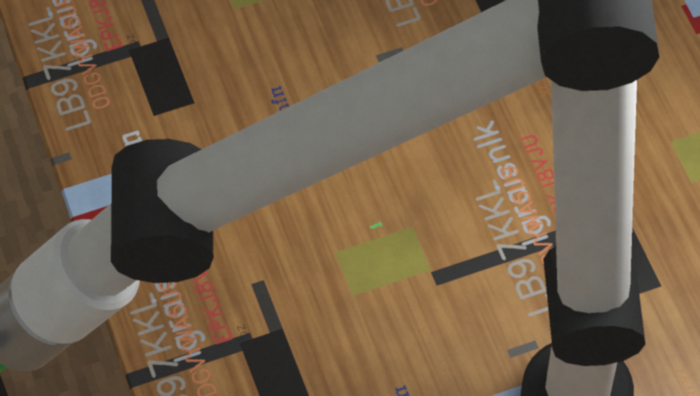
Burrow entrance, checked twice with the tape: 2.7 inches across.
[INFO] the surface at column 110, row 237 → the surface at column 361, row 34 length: 18.2 inches
